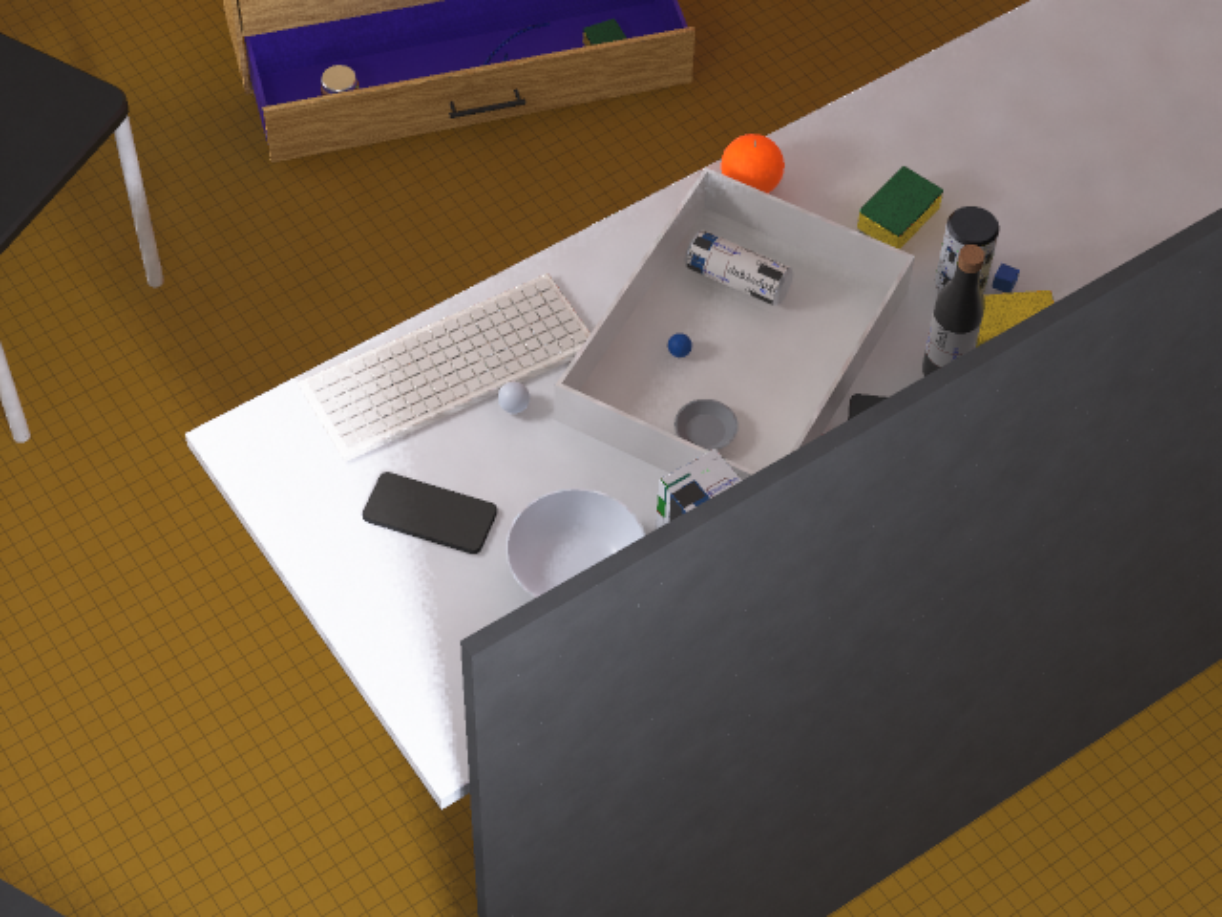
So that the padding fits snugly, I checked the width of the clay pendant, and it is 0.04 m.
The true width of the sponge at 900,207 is 0.08 m.
